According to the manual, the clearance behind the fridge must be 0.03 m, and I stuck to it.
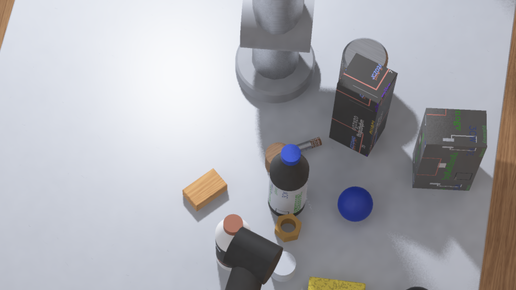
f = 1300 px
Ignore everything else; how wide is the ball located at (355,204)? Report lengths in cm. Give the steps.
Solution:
Depth ≈ 207.0 cm
Edge pixels: (337, 204), (372, 204)
Apparent size = 372 - 337 = 35 px
Real size = depth * apparent size / focal length = 207.0 * 35 / 1300 = 5.6 cm
